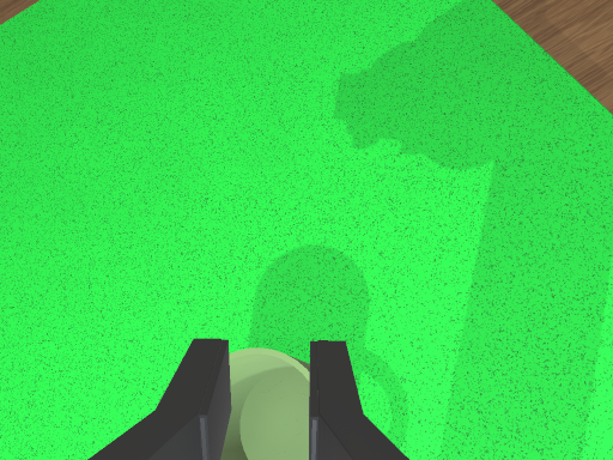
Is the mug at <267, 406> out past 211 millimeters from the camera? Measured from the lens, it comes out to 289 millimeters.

yes

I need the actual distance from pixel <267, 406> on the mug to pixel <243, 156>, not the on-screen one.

173 millimeters

